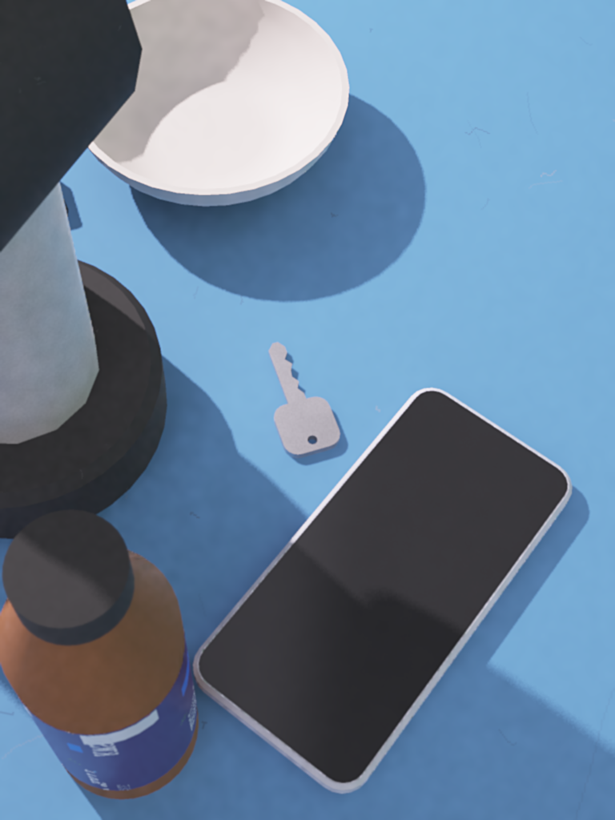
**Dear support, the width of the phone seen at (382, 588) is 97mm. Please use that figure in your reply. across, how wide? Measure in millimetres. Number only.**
97

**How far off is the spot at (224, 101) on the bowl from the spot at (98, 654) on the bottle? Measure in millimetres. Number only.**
435

